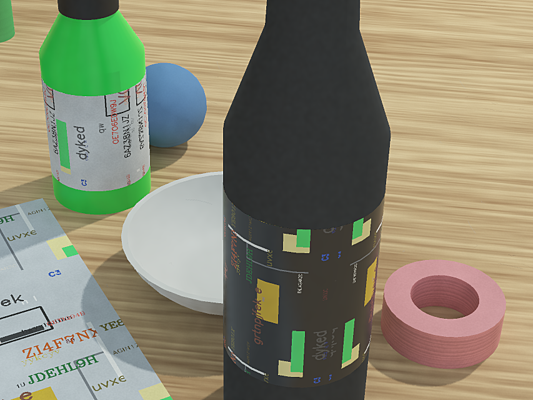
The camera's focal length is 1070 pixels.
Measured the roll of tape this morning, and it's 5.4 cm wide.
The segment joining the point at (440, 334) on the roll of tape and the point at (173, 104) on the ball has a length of 21.3 cm.
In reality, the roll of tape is 5.4 cm wide.
